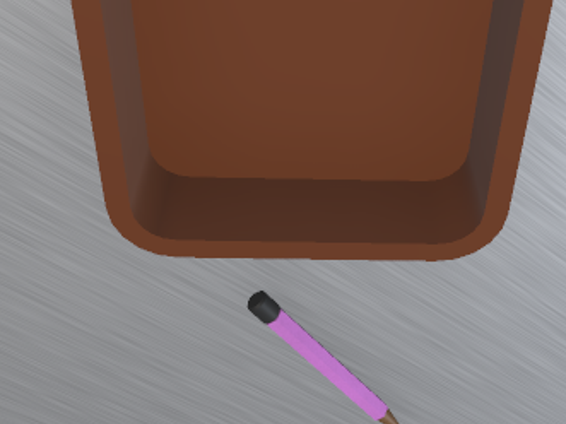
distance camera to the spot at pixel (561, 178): 0.293 m
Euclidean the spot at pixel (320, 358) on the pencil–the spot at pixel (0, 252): 0.137 m
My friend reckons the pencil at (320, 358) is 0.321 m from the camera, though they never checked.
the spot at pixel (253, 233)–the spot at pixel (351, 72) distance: 0.063 m
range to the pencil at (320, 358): 0.349 m
